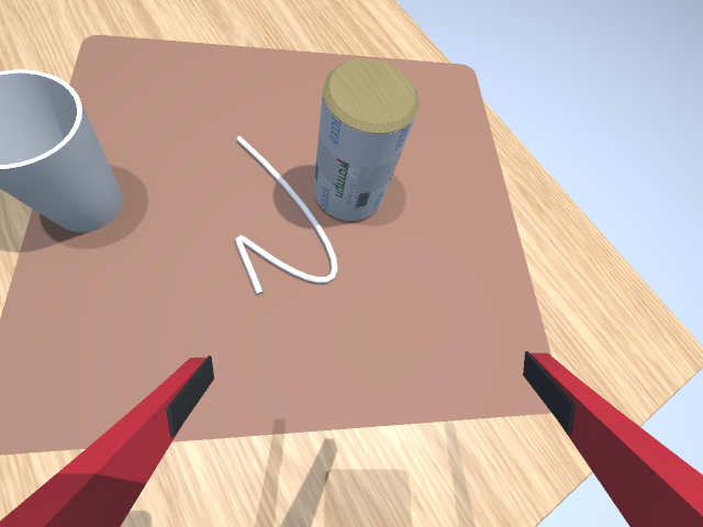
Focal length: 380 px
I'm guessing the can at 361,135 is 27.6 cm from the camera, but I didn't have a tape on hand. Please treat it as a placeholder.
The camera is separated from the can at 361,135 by 24.9 cm.
